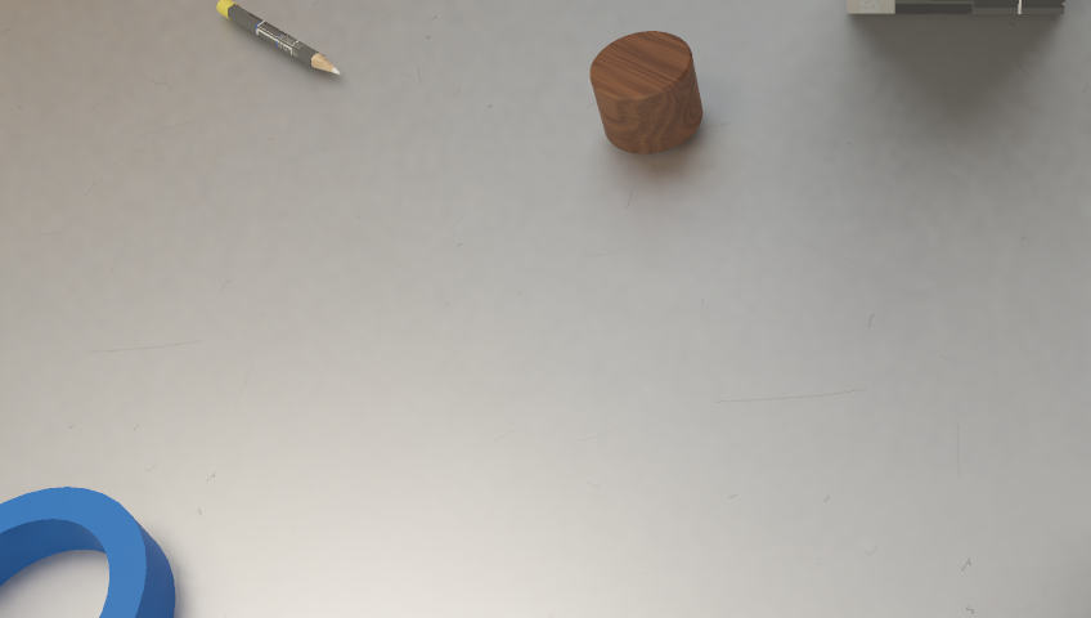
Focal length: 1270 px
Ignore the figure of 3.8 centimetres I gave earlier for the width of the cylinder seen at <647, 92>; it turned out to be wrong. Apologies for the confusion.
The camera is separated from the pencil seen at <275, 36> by 70.4 centimetres.
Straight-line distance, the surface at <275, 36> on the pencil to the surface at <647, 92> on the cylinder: 24.8 centimetres.
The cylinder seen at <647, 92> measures 4.6 centimetres across.
